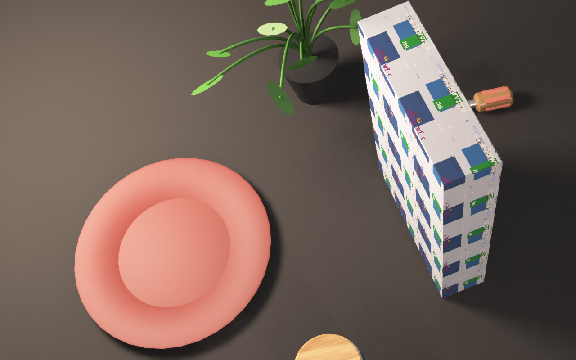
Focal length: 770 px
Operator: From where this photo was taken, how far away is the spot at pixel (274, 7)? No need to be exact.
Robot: roughly 45 in
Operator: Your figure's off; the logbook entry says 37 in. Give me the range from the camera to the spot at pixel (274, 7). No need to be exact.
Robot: 37 in
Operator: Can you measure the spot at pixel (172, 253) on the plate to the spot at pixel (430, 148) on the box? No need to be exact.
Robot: roughly 14 in
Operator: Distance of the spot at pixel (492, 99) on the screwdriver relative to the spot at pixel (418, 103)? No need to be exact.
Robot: roughly 11 in
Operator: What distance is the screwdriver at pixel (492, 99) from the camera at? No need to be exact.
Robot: roughly 32 in
